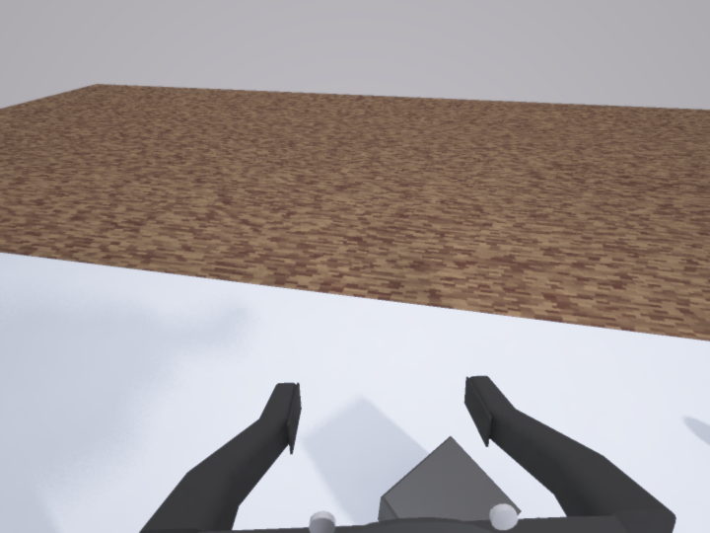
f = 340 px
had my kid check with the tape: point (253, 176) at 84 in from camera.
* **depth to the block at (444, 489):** 5.5 in.
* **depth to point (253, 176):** 84 in.
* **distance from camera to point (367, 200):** 73.9 in.
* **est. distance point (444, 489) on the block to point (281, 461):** 3.3 in.
